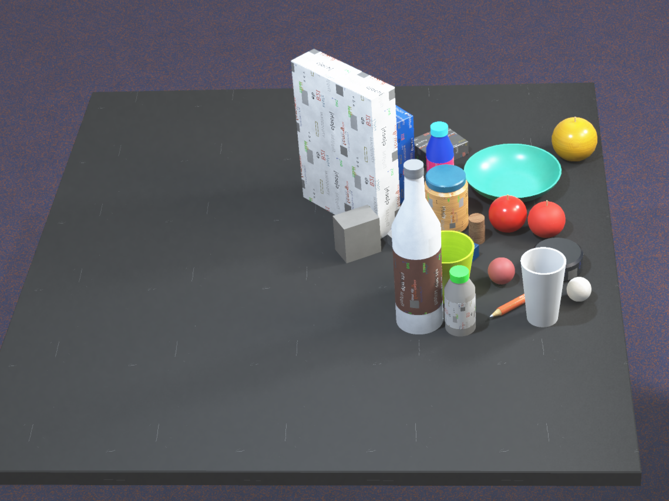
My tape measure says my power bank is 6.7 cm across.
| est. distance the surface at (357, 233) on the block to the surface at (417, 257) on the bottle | 25 cm |
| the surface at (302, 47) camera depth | 510 cm |
